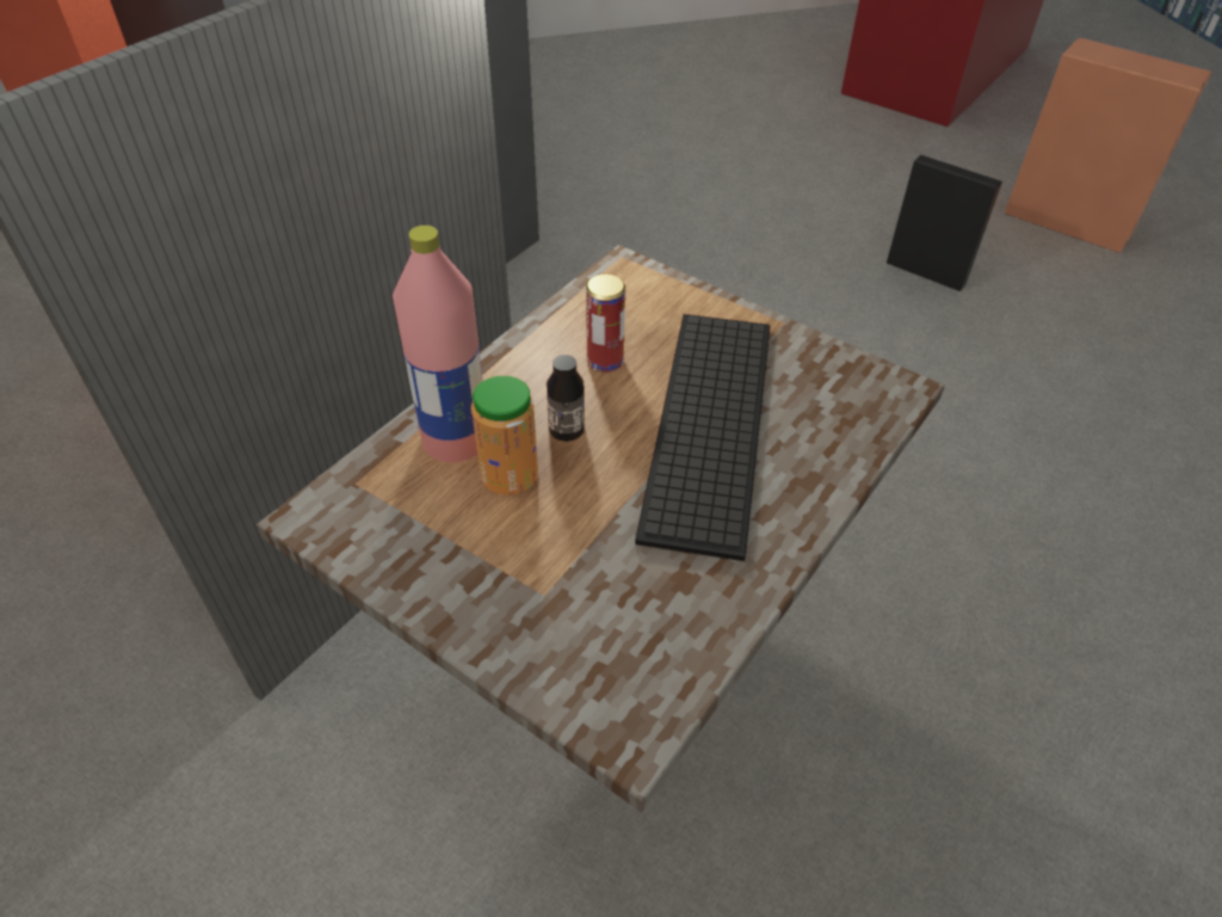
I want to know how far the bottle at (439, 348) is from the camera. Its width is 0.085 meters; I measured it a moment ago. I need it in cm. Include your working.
True size = 8.5 cm (as stated)
Edge pixels: (403, 348), (478, 339)
Apparent size = √((478 − 403)² + (348 − 339)²) = 76 px
Focal length ≈ 920 px
Depth = focal length × true size / apparent size = 920 × 8.5 / 76 = 102.9 cm
